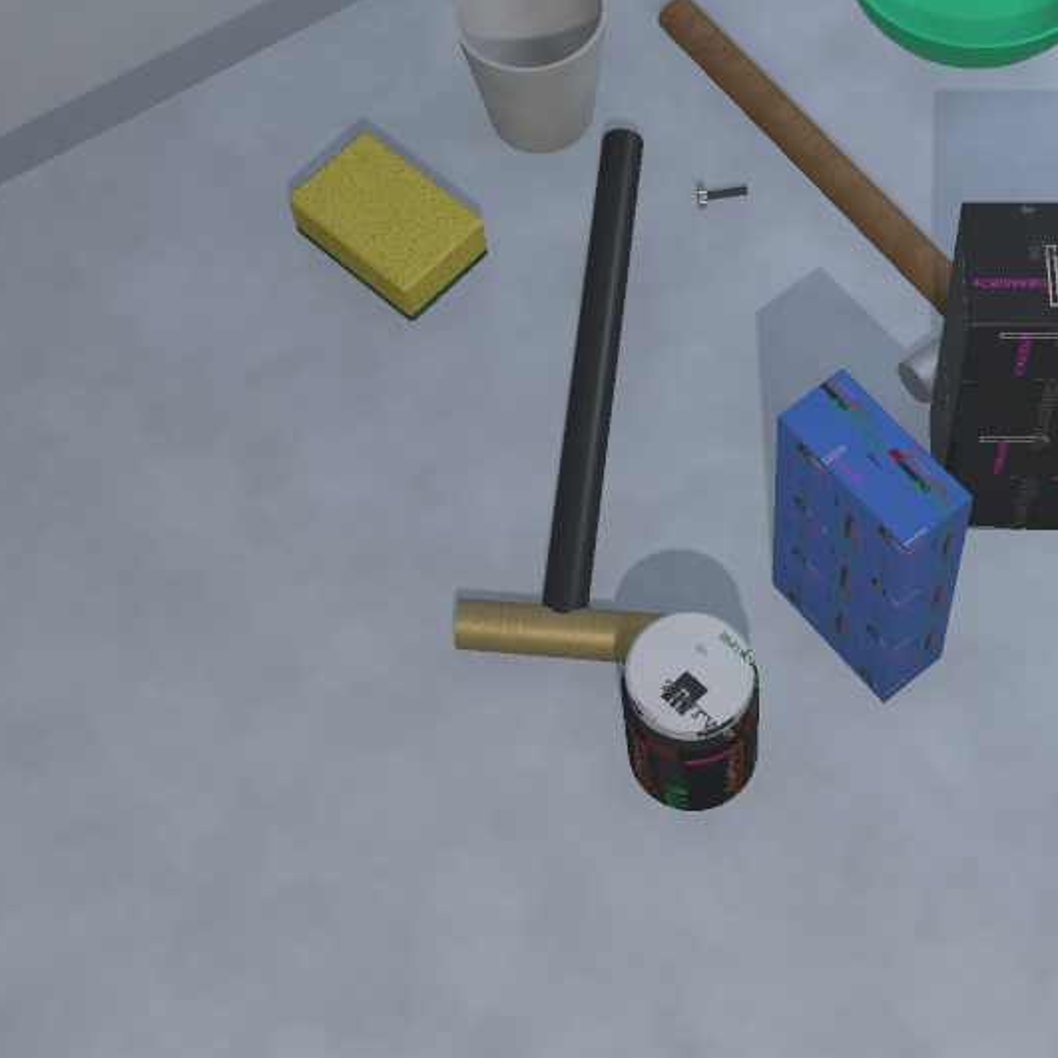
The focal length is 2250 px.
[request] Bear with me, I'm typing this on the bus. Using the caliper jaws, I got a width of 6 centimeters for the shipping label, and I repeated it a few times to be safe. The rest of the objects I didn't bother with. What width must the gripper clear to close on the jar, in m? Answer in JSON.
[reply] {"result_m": 0.064}
